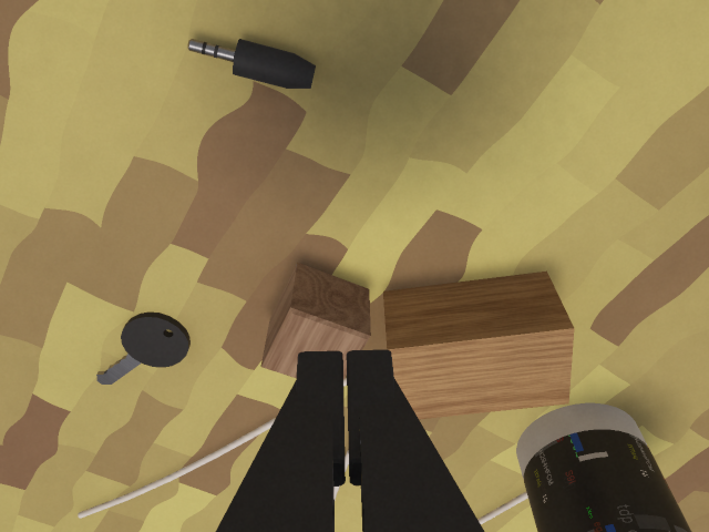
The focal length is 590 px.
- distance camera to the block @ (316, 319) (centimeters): 19.8
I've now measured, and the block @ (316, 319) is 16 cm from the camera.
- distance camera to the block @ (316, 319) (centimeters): 16
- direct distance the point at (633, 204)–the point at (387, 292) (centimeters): 7.6
